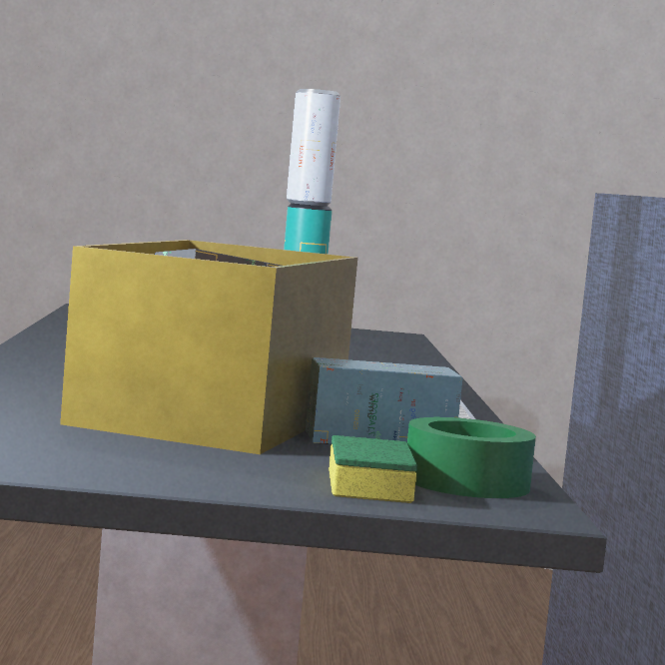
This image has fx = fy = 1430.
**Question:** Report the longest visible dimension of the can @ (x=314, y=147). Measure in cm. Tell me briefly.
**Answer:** Around 13.3 cm, longest side.

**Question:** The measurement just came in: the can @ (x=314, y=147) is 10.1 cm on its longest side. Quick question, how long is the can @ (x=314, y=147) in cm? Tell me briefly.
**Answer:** 10.1 cm.

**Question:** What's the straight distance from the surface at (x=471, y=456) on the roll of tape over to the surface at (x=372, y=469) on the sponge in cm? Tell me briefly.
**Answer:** Straight line: 7.3 cm.

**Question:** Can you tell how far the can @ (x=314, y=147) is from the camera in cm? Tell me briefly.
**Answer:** Depth: 127.2 cm.

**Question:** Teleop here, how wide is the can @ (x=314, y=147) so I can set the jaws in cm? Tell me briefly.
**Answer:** 3.8 cm wide.

